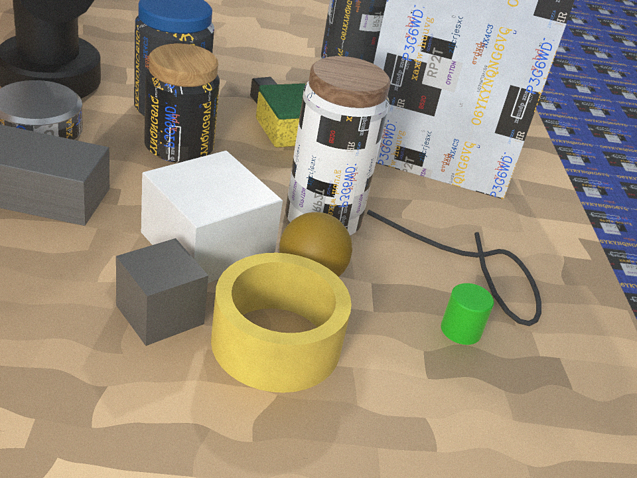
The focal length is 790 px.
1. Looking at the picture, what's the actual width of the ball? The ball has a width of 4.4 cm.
4.4 cm
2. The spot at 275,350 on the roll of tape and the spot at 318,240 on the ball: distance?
about 9.2 cm
